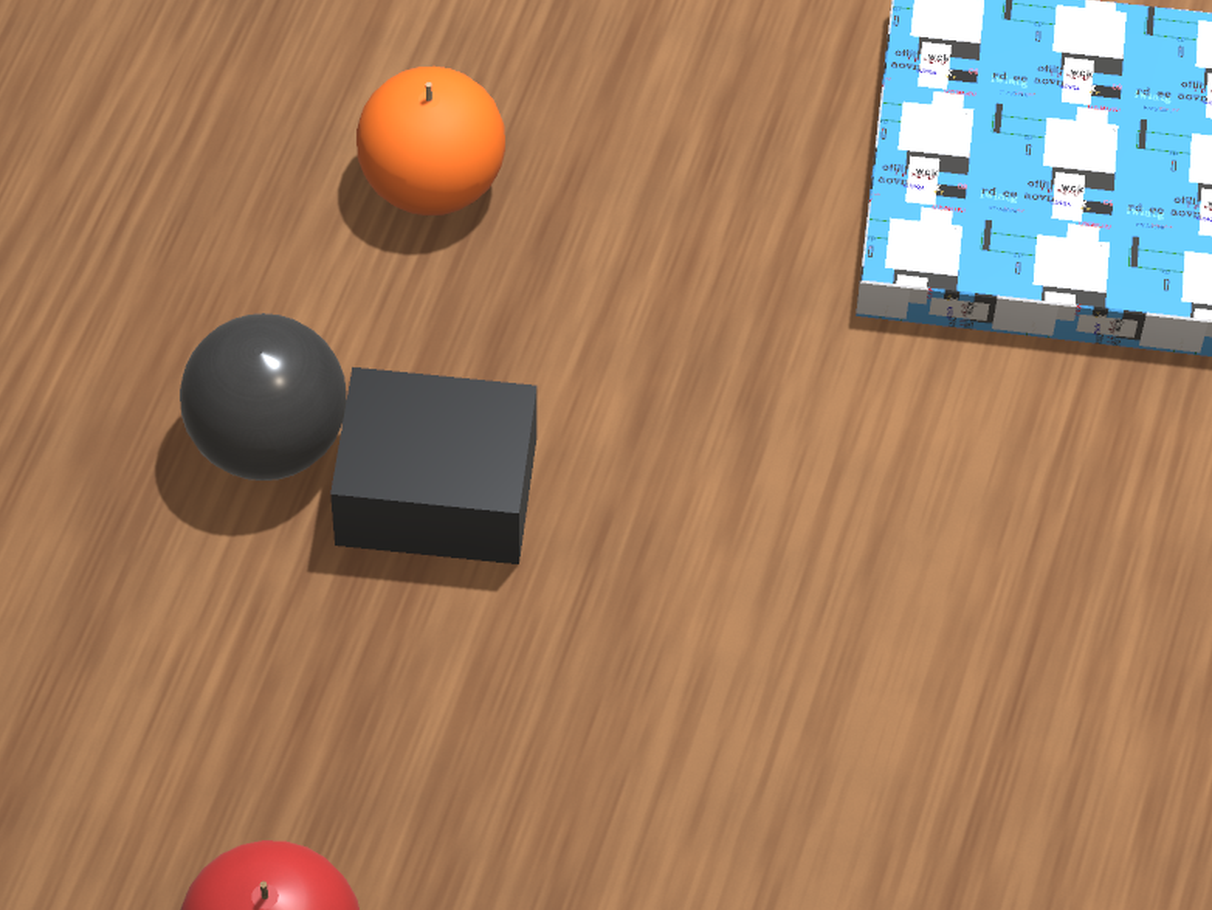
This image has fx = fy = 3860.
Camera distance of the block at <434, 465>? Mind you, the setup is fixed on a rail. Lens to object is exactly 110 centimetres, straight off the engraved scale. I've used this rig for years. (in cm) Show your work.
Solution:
Depth = 110.0 cm (your figure)
So the depth is 110.0 cm.
